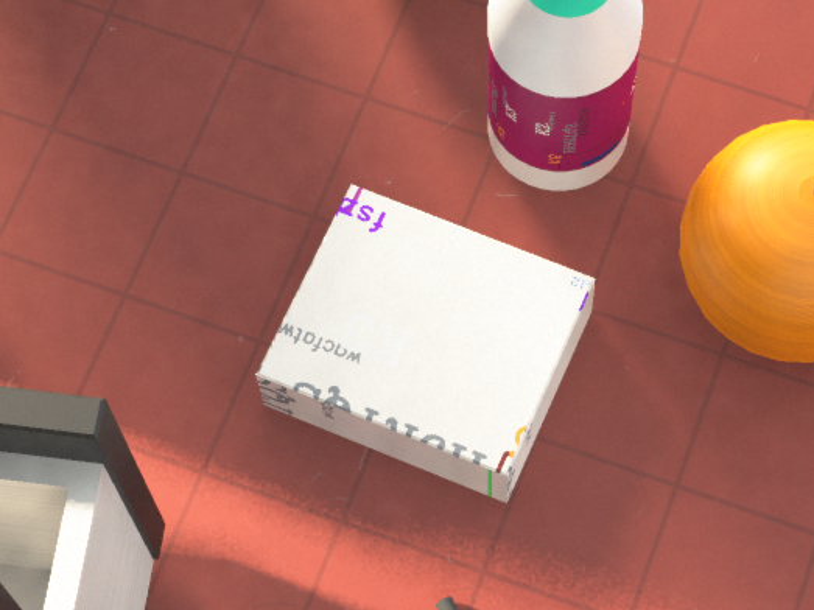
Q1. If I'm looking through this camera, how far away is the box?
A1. ~69.4 centimetres.

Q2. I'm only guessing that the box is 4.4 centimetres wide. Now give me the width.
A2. ~9 centimetres.

